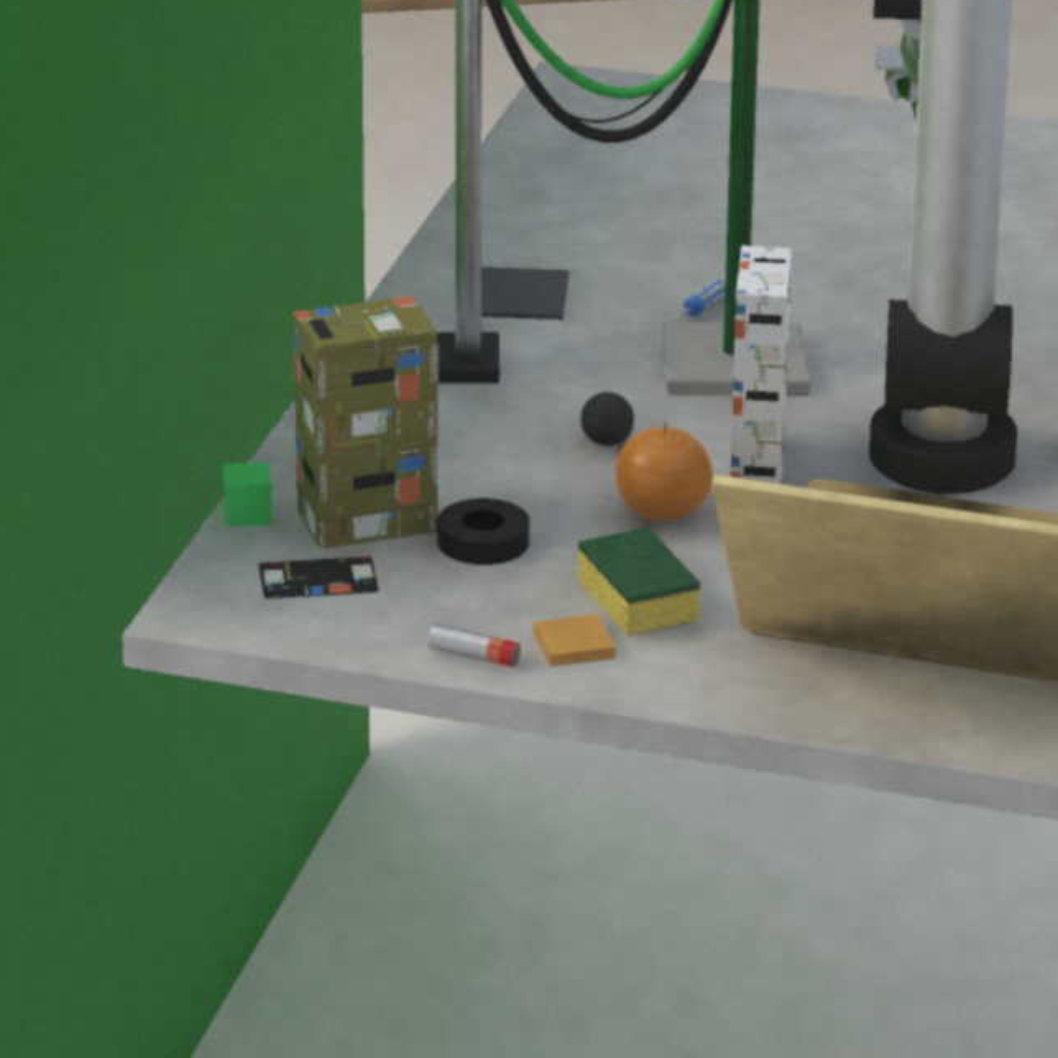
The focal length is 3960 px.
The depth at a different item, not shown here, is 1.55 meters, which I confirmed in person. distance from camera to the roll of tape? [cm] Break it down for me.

Physical size ≈ 6.9 cm
Endpoints: (437, 531), (529, 531)
Size in the image = 529 - 437 = 92 px
Distance from the camera = focal length · physical size / size in the image = 3960 · 6.9 / 92 = 297.0 cm
